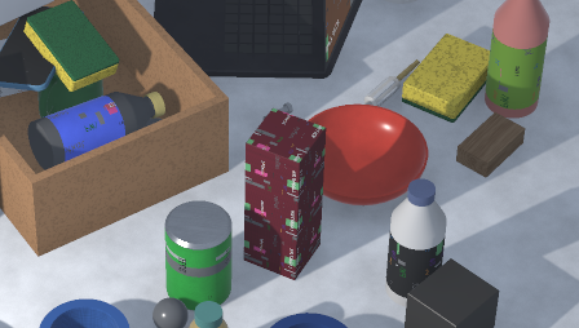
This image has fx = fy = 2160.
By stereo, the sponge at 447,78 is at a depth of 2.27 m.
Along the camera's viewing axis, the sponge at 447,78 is 2.27 m out.
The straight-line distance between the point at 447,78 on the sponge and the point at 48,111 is 0.42 m.
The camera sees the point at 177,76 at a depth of 2.19 m.
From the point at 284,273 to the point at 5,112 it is 0.37 m.
